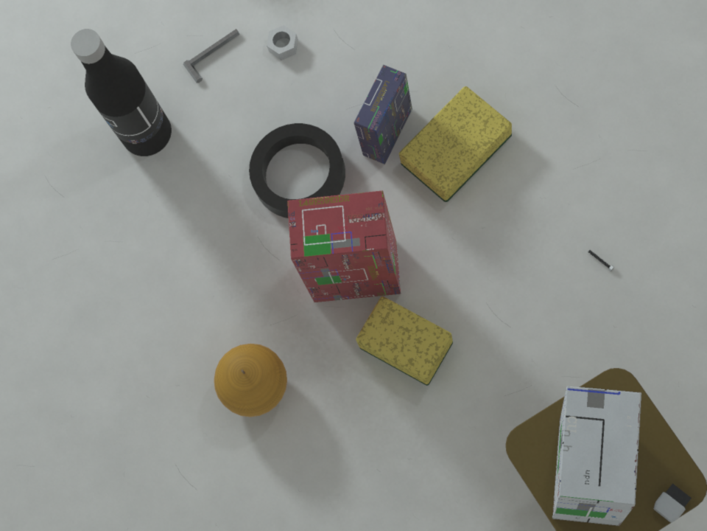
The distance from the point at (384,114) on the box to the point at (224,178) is 22 cm.
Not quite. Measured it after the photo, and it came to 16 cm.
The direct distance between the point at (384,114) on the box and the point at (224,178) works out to 16 cm.
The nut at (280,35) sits 114 cm from the camera.
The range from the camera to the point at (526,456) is 93 cm.
